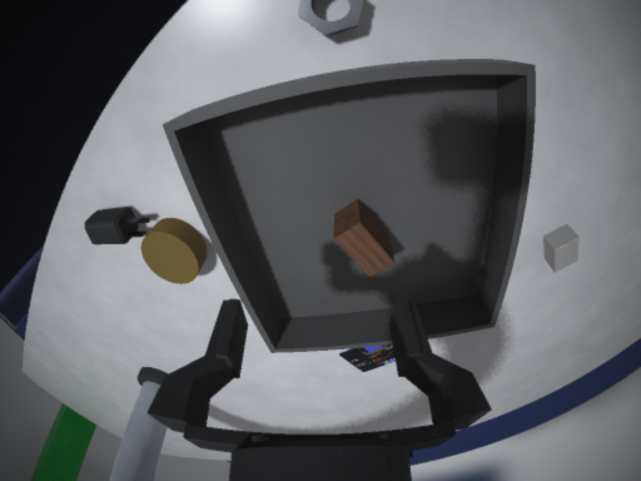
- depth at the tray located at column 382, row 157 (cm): 18.1
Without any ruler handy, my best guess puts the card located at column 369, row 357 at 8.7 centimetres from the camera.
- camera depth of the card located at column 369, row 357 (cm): 31.6
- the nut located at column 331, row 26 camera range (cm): 12.5
